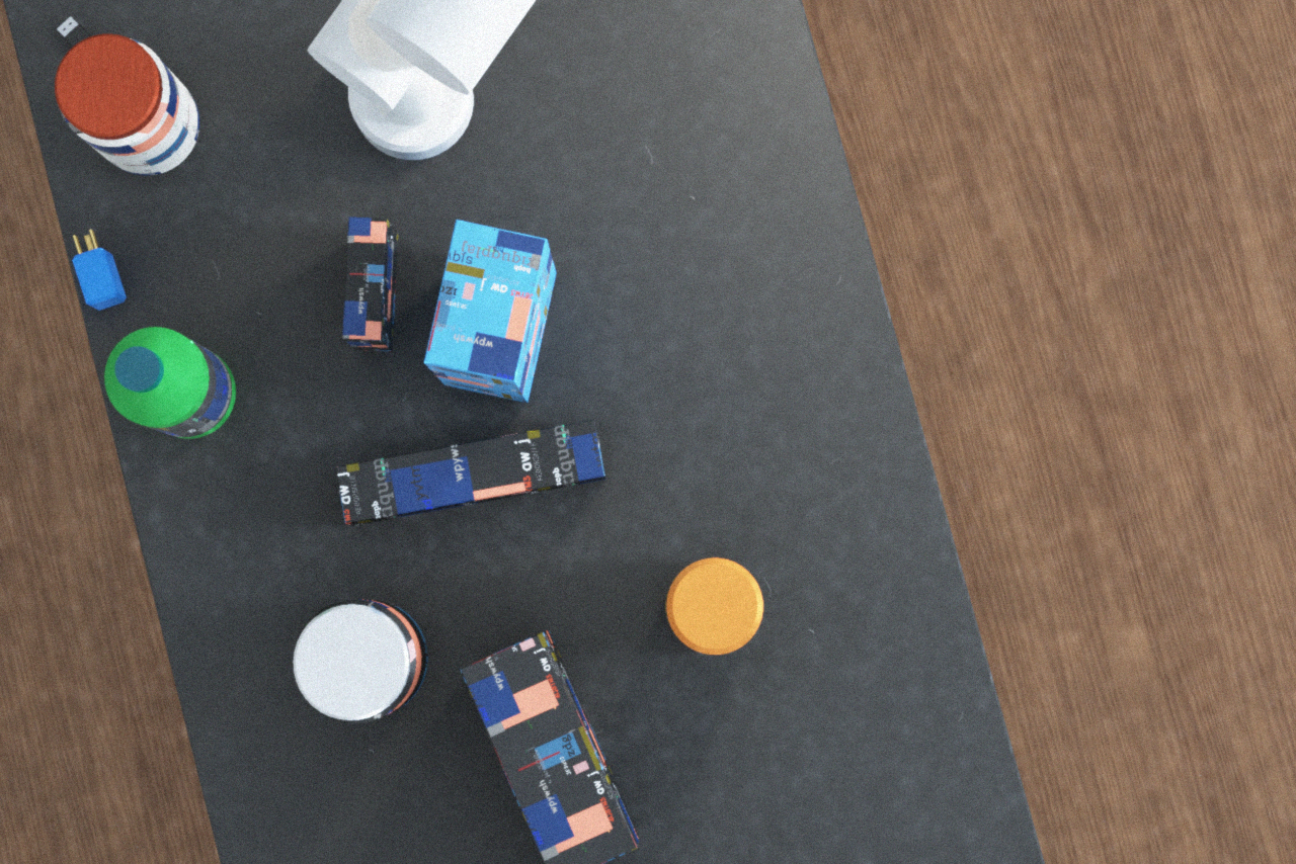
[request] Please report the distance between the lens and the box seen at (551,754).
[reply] around 149 centimetres
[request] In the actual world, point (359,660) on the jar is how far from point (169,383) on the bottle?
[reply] around 23 centimetres
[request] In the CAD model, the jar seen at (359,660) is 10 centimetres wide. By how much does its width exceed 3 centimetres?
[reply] 7 centimetres
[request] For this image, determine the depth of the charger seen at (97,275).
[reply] around 166 centimetres
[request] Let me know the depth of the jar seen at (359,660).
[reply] around 156 centimetres
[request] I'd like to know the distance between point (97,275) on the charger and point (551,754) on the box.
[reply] around 51 centimetres
